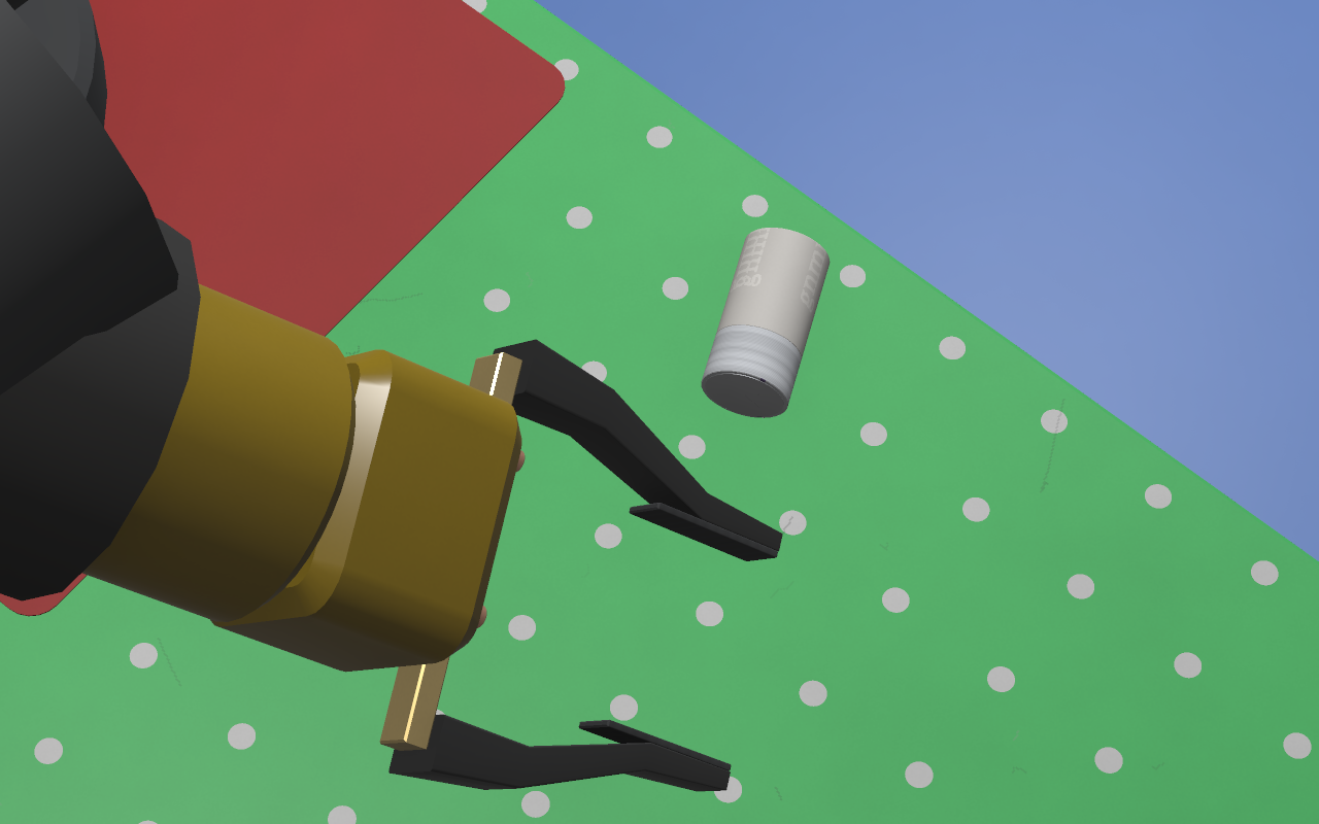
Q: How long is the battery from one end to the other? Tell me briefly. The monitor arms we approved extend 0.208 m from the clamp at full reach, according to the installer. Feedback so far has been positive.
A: The overall length of the battery works out to 0.055 m.
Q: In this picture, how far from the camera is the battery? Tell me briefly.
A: The distance from the camera to the battery is 0.966 m.
